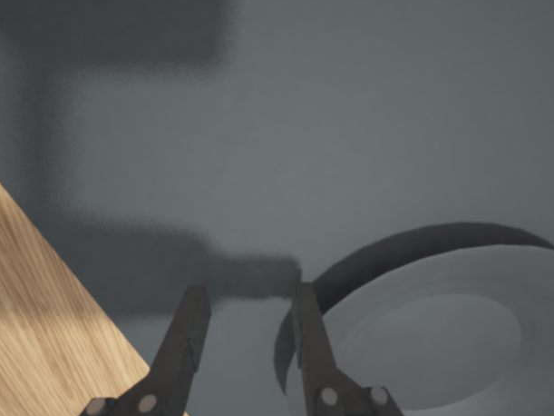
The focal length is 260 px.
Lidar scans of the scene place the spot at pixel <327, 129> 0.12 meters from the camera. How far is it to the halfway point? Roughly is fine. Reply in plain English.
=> Going by the figure you gave, it's 0.06 meters.
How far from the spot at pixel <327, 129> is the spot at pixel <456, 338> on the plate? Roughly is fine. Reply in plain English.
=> I get 0.16 meters.
